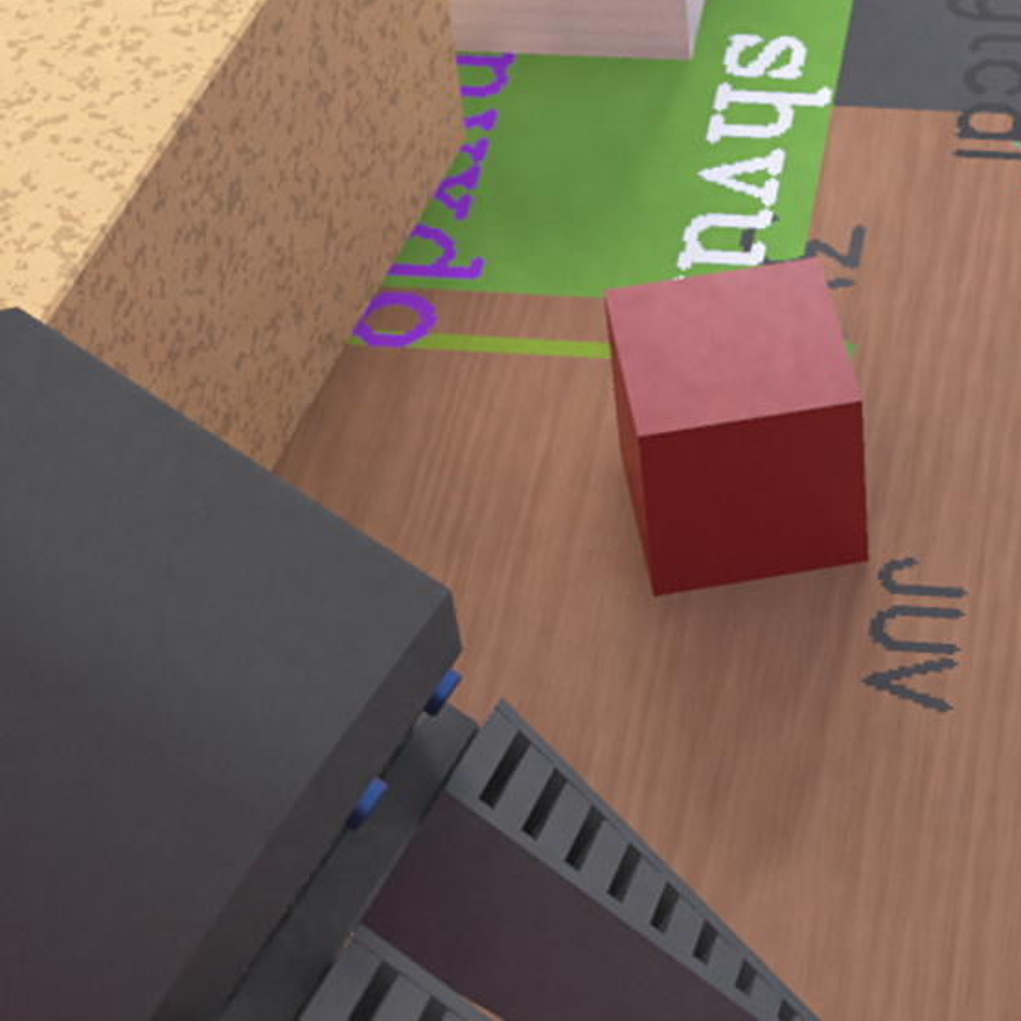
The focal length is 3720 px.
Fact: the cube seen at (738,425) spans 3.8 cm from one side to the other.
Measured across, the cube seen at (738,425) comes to 3.8 cm.
